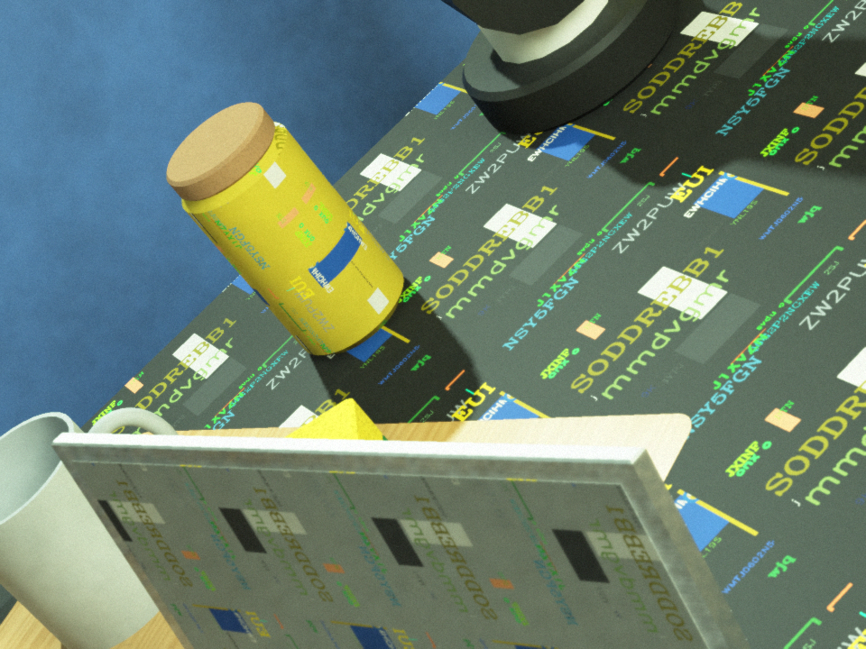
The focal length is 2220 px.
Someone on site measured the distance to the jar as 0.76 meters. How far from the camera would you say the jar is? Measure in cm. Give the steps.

Distance from the camera ≈ 76.0 cm (given)
So the depth is 76.0 cm.
